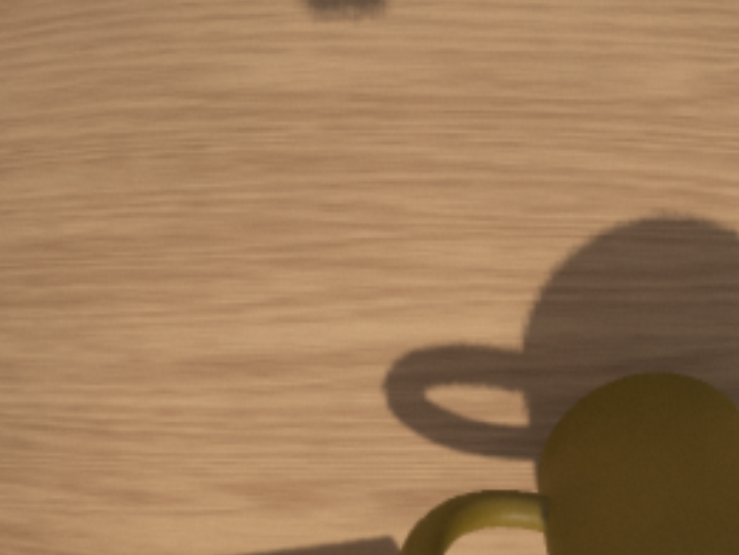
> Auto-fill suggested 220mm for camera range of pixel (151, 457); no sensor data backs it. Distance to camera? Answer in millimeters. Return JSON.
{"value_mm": 244}
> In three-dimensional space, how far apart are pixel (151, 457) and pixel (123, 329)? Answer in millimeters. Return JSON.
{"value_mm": 40}
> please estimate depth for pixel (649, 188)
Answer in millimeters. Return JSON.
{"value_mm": 209}
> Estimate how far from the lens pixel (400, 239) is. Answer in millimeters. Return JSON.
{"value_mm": 220}
